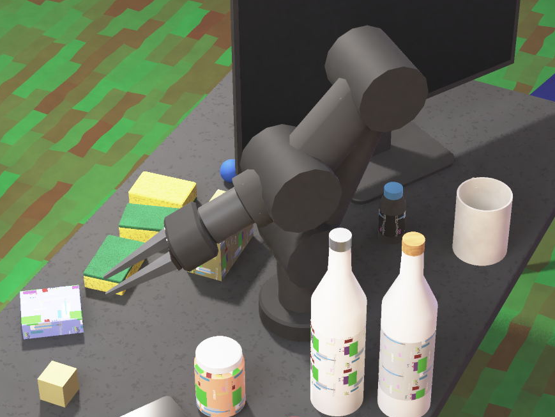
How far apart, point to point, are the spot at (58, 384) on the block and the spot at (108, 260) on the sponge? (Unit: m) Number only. 0.28
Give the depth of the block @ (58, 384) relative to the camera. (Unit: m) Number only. 2.23
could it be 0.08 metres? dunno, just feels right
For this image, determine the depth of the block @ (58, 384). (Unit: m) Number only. 2.23
